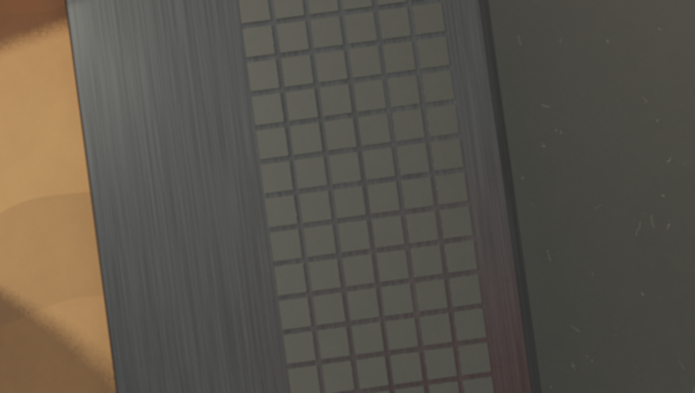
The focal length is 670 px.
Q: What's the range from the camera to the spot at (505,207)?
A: 37.1 centimeters
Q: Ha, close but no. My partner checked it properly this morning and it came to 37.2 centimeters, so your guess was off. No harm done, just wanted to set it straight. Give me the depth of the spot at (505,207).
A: 37.2 centimeters
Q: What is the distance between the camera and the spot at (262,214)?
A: 37.2 centimeters
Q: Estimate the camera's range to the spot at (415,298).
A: 37.2 centimeters
